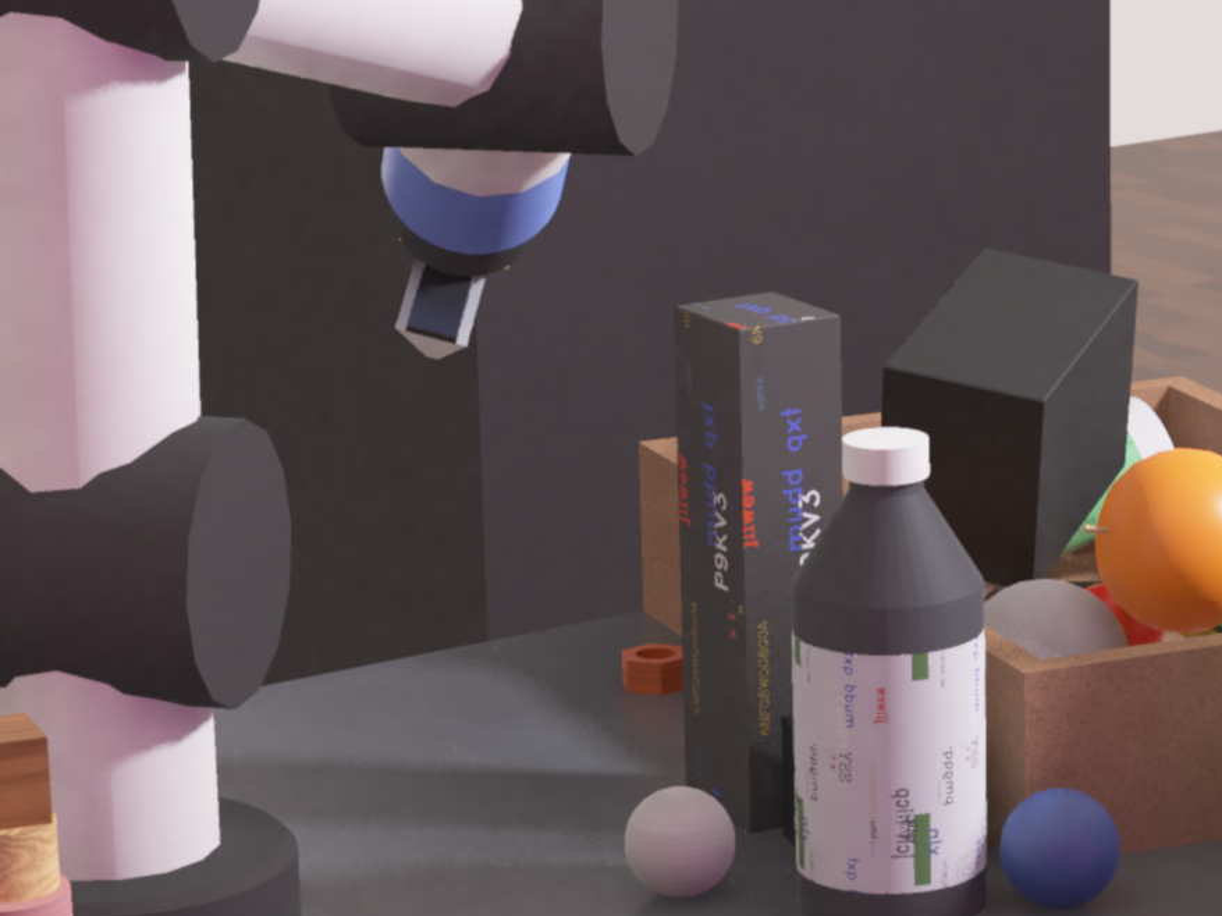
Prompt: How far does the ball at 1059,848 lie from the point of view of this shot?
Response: Around 1.8 m.

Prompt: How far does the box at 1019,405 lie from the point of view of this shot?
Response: About 2.02 m.

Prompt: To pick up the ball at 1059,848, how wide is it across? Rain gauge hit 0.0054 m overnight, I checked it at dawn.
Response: Approximately 0.04 m.

